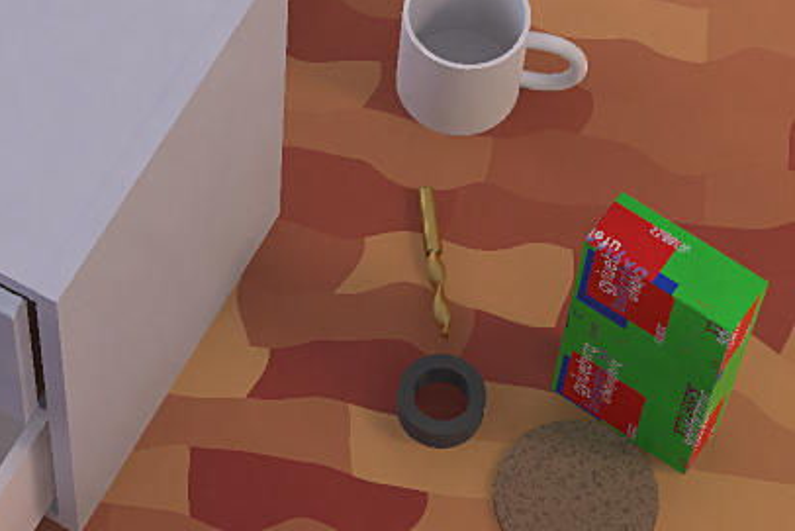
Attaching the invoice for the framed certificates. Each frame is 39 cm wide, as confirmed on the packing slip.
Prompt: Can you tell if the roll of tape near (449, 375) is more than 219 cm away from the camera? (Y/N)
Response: N

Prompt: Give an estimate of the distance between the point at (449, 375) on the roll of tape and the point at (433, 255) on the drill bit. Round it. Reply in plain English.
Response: Straight-line distance, the point at (449, 375) on the roll of tape to the point at (433, 255) on the drill bit: 8 cm.

